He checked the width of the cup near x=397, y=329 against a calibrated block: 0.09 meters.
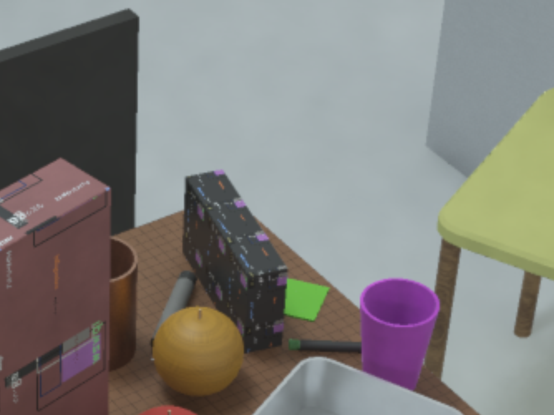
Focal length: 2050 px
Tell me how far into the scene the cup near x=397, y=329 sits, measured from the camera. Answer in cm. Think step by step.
True span ≈ 9.0 cm (your figure)
Endpoints: (360, 319), (428, 340)
Apparent span = √((428 − 360)² + (340 − 319)²) = 71 px
Depth = focal length × true span / apparent span = 2050 × 9.0 / 71 = 259.9 cm
